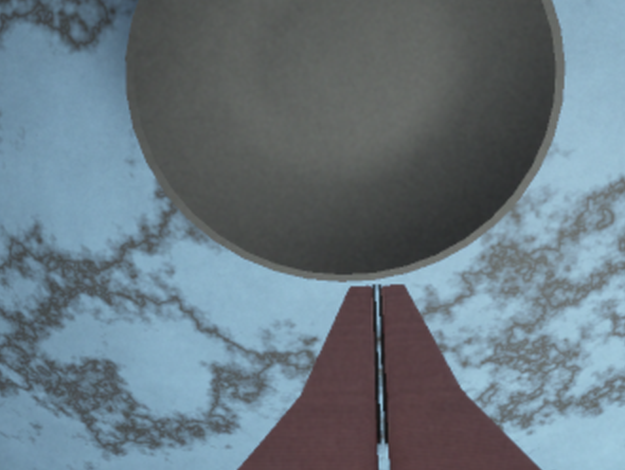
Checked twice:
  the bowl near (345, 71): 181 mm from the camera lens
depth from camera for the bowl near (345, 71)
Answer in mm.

181

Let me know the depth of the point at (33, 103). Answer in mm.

196

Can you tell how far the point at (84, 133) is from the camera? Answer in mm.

202

